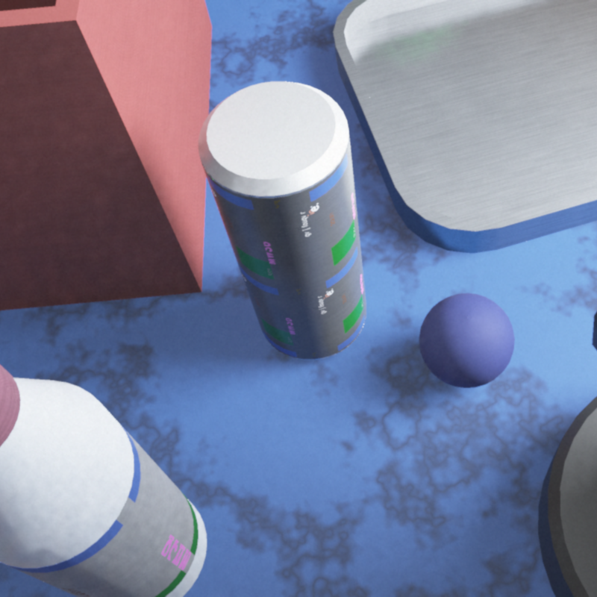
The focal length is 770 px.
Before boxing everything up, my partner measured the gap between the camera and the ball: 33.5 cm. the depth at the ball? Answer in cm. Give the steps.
Depth: about 33.5 cm (given)
Answer: 33.5 cm
